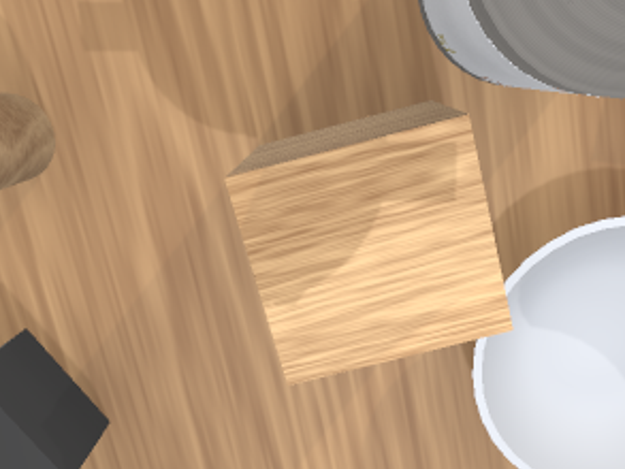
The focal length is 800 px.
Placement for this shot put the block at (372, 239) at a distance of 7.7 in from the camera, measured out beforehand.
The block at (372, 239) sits 7.7 in from the camera.
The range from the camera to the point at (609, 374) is 11.2 in.
